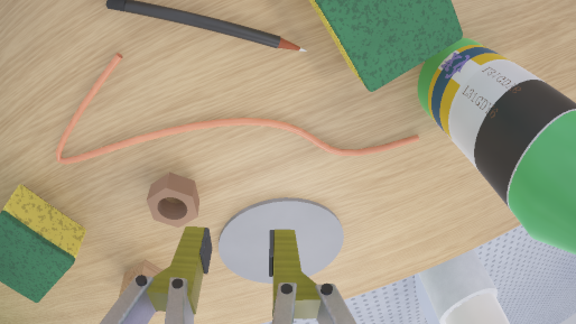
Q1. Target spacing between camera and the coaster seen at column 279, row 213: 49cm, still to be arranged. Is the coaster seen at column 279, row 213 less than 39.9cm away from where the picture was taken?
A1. Yes.

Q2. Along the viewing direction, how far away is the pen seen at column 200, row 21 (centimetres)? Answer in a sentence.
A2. The distance between the lens and the pen seen at column 200, row 21 is 16.1cm.

